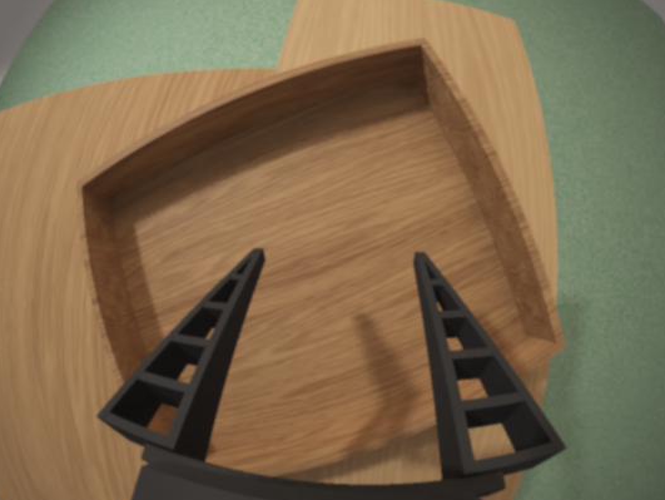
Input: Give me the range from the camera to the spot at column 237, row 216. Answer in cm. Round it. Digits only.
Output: 20
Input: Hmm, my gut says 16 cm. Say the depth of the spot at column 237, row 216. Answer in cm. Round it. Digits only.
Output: 20
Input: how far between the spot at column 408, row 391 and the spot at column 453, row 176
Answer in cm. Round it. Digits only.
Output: 16
